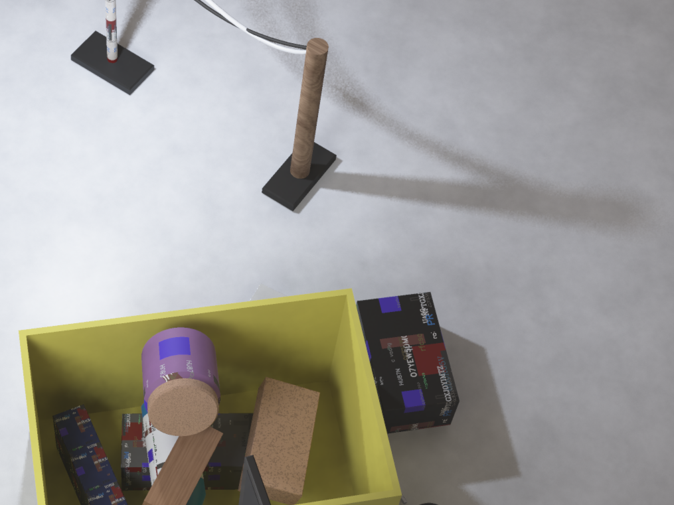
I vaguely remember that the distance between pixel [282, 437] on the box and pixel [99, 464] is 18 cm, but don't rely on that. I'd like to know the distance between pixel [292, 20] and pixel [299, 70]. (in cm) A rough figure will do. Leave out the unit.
9
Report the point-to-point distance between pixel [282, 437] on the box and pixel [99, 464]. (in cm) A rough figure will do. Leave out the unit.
21
